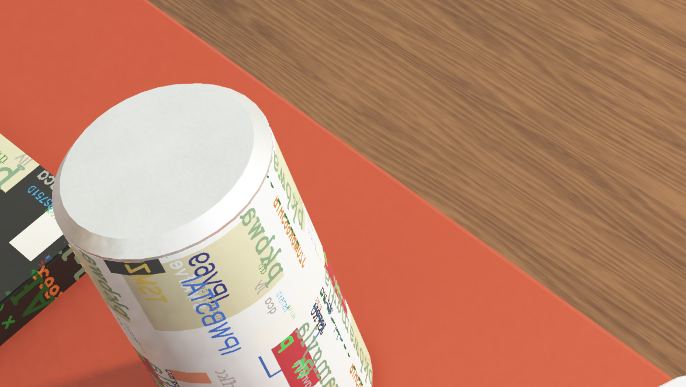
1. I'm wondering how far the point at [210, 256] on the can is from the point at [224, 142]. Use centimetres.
Around 3.3 centimeters
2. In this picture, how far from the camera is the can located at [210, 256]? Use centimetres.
Around 43.2 centimeters
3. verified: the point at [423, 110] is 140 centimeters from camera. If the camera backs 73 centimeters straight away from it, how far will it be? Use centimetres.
213 centimeters
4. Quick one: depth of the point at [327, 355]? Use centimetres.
Around 46.1 centimeters
